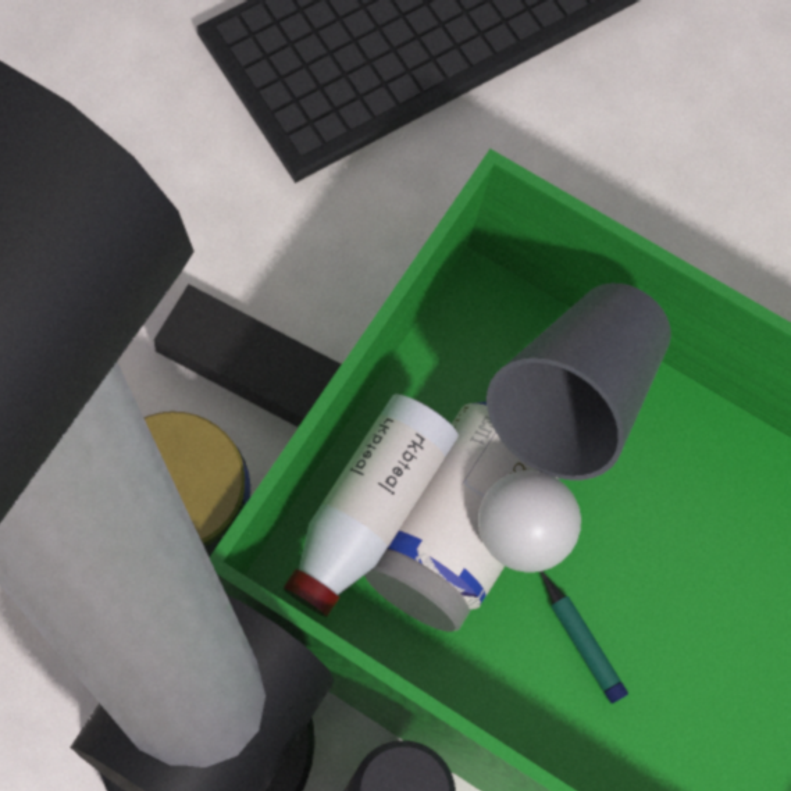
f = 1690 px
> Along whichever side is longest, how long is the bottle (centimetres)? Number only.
13
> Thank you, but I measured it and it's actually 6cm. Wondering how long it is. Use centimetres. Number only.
6
